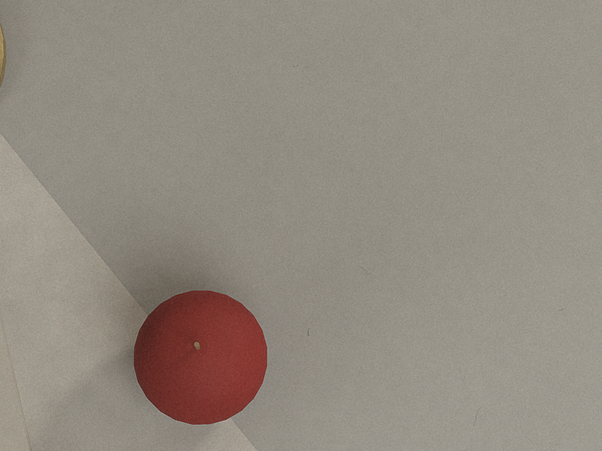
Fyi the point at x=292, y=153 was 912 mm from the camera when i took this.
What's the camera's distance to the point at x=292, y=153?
912 mm.
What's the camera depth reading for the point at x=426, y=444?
860 mm.
